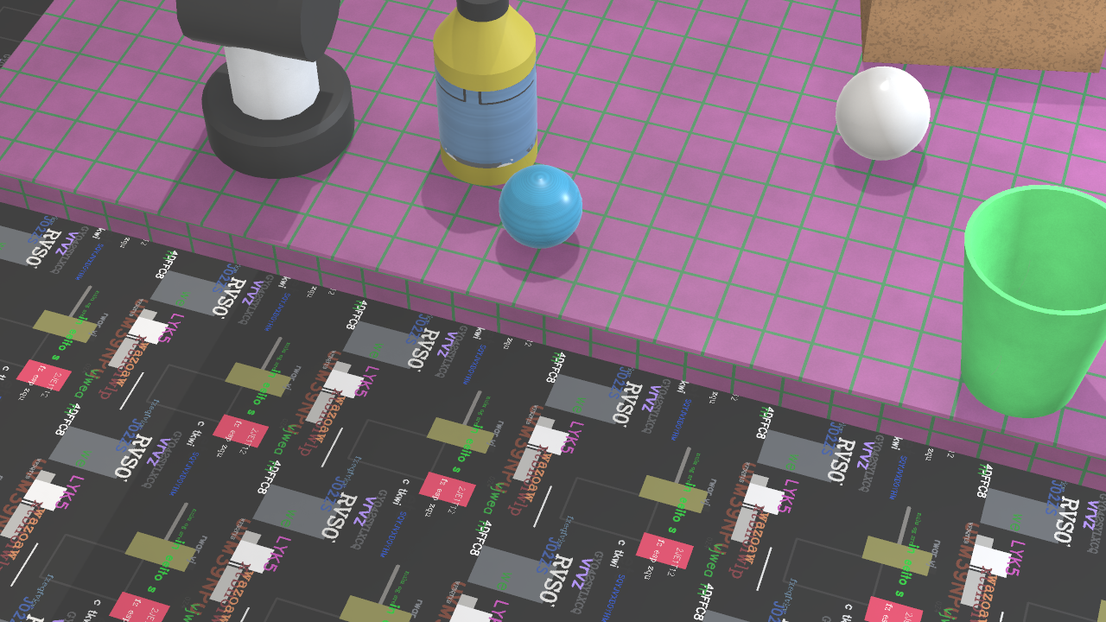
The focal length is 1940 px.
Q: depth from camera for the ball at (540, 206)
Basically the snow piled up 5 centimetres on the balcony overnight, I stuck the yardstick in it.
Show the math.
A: Actual span ≈ 4.8 cm
Edge pixels: (503, 188), (577, 225)
Span in pixels = sqrt((577 - 503)^2 + (225 - 188)^2) = 83 px
Distance from the camera = focal length * actual span / span in pixels = 1940 * 4.8 / 83 = 112.2 cm
